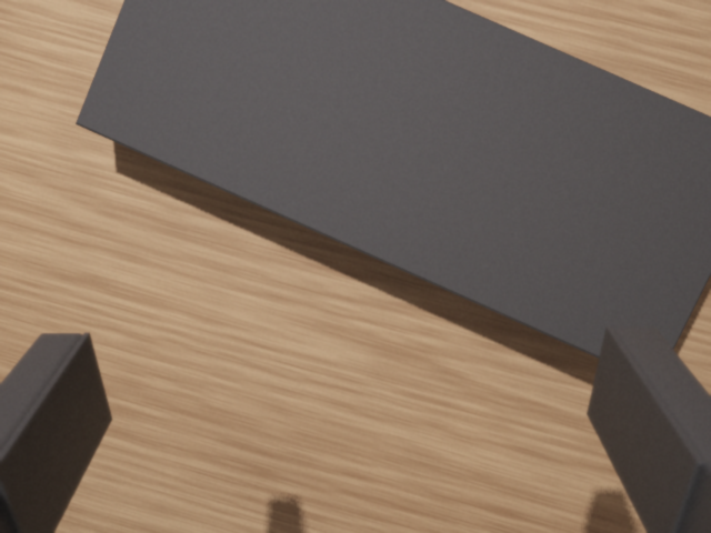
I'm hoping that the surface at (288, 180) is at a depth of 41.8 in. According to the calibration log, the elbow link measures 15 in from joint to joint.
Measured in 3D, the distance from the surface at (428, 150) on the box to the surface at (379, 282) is 2.2 in.
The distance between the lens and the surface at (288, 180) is 7.8 in.
